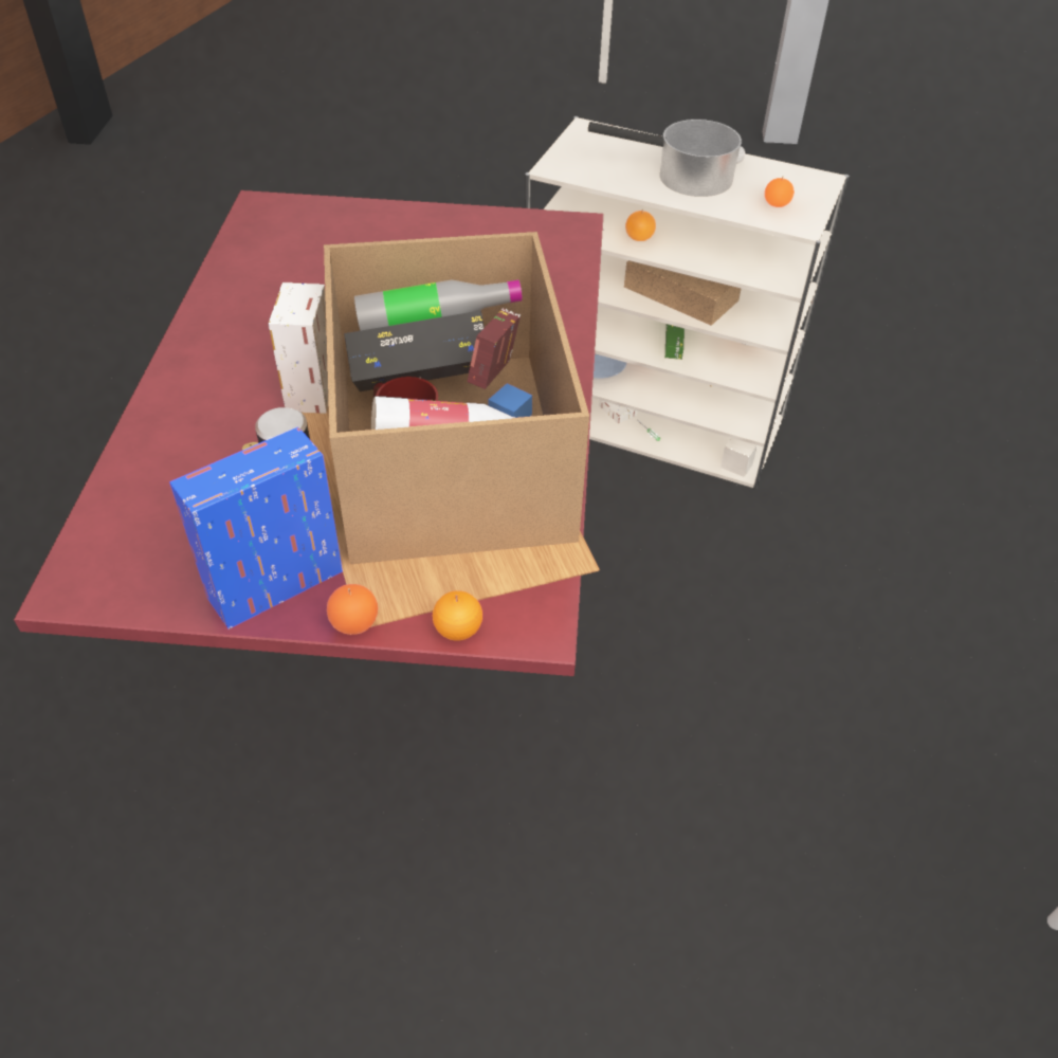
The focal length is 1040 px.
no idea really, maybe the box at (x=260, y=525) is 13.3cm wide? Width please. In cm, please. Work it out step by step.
Depth ≈ 121.3 cm
Opposite edges: (194, 557), (329, 499)
Size in pixels = √((329 − 194)² + (557 − 499)²) = 147 px
Actual size = depth × size in pixels ÷ focal length = 121.3 × 147 ÷ 1040 = 17.1 cm
